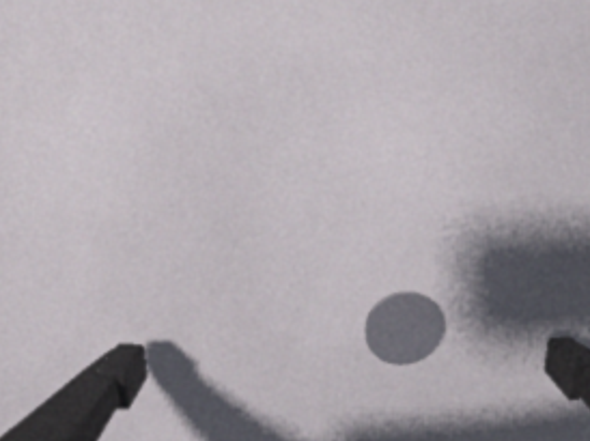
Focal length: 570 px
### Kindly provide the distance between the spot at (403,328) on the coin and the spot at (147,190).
3.1 inches

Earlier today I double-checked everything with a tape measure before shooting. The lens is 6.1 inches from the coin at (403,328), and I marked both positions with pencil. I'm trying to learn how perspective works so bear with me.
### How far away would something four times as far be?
24.4 inches

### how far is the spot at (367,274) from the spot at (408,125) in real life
1.6 inches

